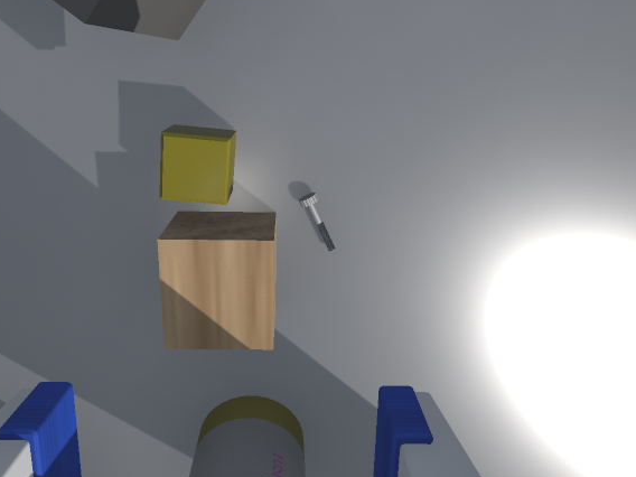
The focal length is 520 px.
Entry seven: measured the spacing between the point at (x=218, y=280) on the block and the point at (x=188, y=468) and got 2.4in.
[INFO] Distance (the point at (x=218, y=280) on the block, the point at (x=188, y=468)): 2.4in
